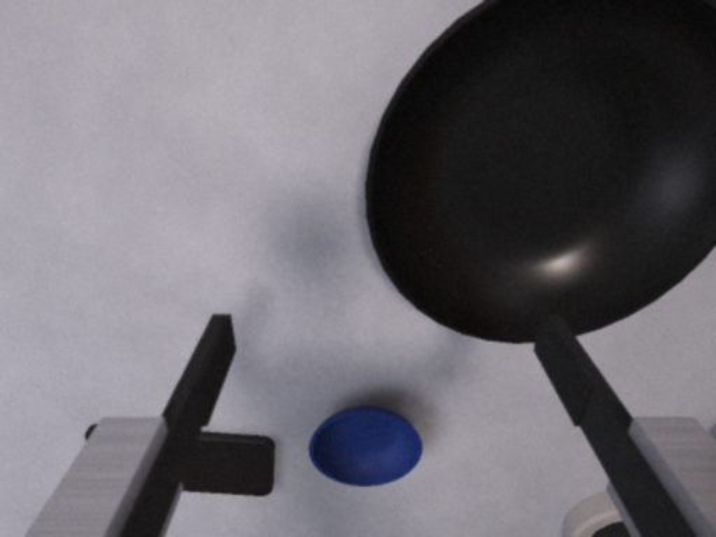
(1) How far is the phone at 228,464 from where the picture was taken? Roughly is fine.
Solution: 0.37 metres
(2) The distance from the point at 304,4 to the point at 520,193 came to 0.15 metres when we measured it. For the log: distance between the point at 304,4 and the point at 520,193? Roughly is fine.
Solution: 0.15 metres
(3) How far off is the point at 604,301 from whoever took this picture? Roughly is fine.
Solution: 0.26 metres
